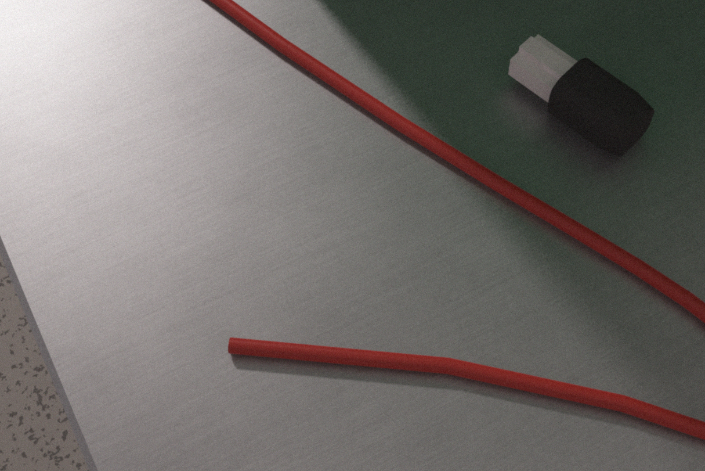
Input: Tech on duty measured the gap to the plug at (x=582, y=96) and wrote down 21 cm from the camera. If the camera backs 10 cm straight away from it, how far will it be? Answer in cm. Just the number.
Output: 31
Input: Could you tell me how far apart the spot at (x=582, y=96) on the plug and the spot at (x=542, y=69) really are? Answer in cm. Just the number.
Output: 1.1
